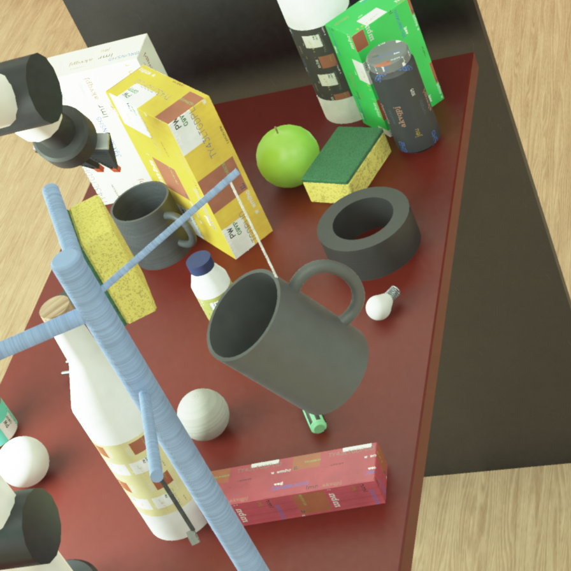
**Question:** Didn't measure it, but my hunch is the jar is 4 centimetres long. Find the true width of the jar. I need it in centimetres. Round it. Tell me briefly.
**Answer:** 6 centimetres

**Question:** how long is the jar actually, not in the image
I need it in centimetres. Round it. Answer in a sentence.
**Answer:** I make the jar about 15 centimetres.

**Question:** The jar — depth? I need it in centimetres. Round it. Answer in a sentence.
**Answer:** I'd estimate 172 centimetres.

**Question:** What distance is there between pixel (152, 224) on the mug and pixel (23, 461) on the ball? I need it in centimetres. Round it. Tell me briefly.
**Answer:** 37 centimetres or so.

